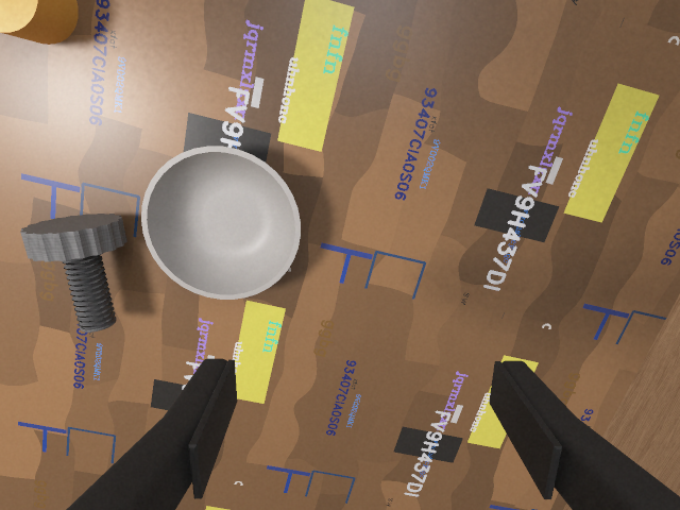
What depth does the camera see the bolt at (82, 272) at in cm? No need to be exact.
23 centimetres

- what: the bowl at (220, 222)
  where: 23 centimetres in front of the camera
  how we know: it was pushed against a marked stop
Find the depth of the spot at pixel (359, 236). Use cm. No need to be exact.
24 centimetres

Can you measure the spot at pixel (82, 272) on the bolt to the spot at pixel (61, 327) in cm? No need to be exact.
7 centimetres

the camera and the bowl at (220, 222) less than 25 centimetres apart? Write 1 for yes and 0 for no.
1

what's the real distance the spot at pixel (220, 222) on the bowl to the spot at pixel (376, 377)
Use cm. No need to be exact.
14 centimetres

